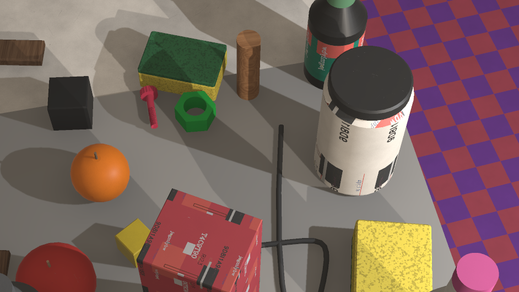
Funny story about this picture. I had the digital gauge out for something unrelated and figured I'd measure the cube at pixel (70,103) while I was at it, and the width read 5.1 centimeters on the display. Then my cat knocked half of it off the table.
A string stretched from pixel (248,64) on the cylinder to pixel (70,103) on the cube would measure 20.6 centimeters.
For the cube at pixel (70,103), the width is 5.1 centimeters.
